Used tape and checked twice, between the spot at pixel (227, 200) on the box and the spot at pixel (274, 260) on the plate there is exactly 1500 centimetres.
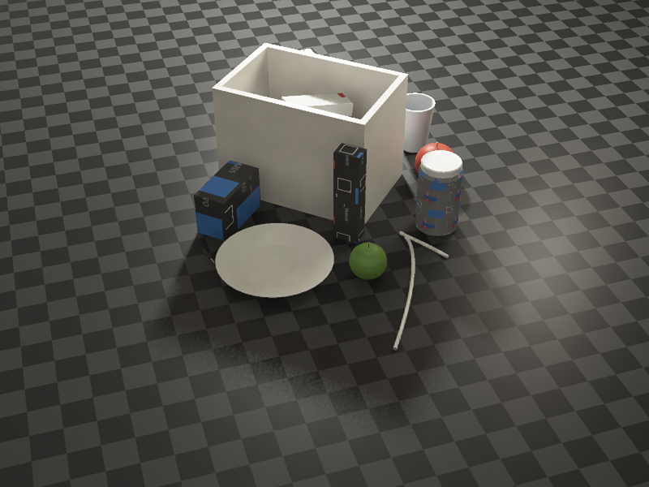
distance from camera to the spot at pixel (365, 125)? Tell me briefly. It's roughly 164 centimetres from the lens.
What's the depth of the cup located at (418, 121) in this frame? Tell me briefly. Approximately 192 centimetres.
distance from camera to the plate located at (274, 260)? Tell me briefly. Roughly 169 centimetres from the viewpoint.
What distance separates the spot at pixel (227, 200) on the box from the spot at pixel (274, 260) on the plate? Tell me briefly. That 1500 centimetres doesn't fit this picture. I'd estimate 13 centimetres.
